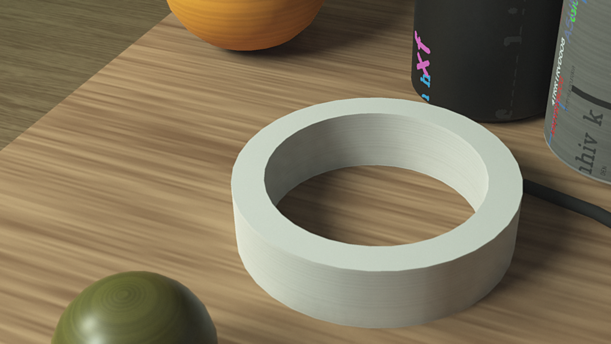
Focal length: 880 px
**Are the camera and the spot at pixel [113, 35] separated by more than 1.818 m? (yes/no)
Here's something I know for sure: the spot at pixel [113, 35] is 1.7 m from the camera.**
no

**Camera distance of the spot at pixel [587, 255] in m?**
The depth is 0.269 m.

